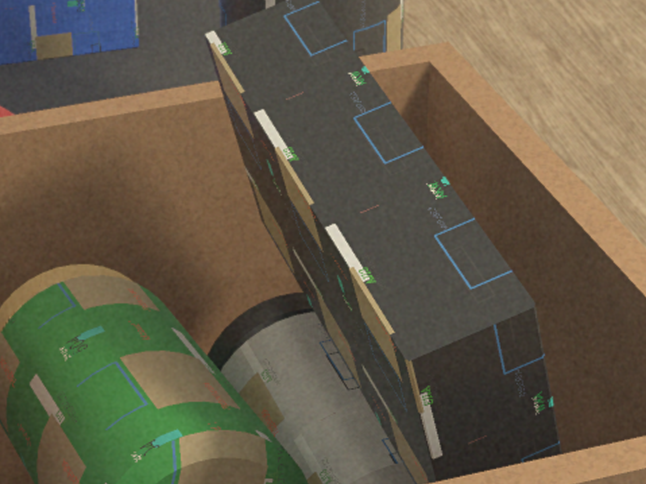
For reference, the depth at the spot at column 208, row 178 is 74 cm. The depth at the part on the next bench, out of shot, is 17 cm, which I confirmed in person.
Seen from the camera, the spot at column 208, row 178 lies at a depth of 74 cm.
